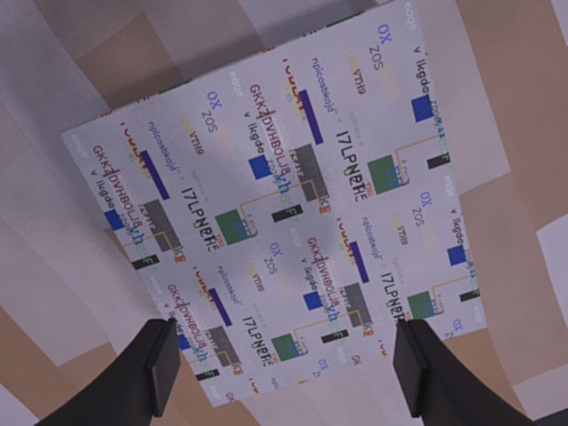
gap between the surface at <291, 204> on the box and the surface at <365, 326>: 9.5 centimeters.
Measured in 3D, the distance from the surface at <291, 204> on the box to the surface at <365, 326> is 9.5 centimeters.
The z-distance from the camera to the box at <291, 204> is 22.1 centimeters.
